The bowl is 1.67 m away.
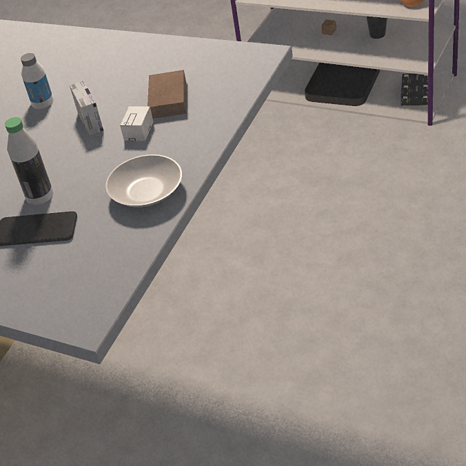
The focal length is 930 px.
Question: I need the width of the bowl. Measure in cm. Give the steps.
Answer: Distance from the camera = 167.0 cm, as given
Opposite edges: (106, 190), (181, 171)
Size in pixels = sqrt((181 - 106)^2 + (190 - 171)^2) = 77 px
Real size = distance from the camera * size in pixels / focal length = 167.0 * 77 / 930 = 13.8 cm
